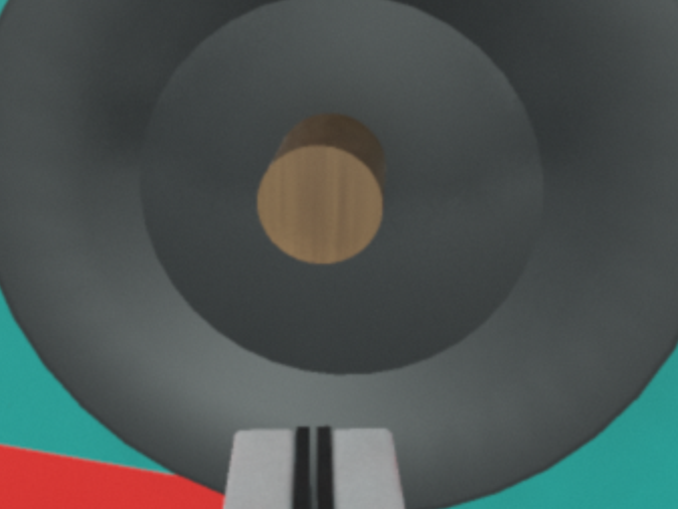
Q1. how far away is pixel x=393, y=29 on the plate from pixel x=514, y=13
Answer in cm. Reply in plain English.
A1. Around 3.9 centimeters, point to point.

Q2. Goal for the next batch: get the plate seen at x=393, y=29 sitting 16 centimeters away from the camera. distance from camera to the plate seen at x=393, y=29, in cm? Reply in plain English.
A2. I'd estimate 26.2 centimeters.

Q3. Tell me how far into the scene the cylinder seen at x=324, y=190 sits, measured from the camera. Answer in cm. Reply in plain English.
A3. Roughly 24.4 centimeters from the viewpoint.

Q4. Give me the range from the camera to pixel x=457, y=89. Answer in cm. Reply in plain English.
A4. I'd say 26.8 centimeters.

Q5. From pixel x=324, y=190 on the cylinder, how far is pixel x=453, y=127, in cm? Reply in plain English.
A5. I'd say 5.8 centimeters.

